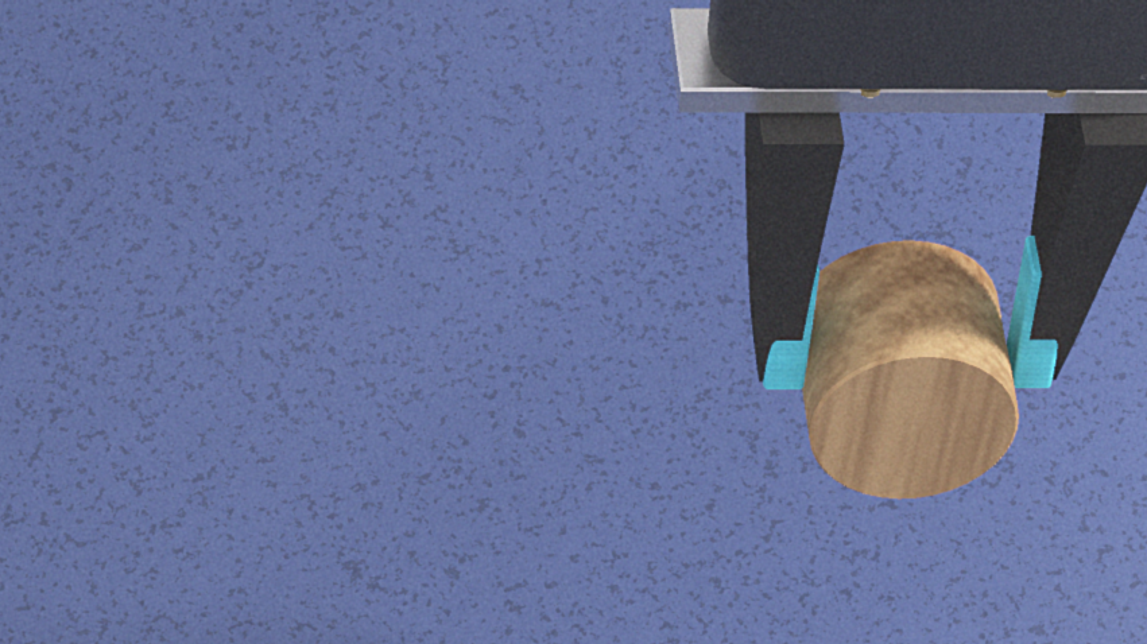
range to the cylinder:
92cm
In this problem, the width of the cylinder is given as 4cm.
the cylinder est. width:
4cm
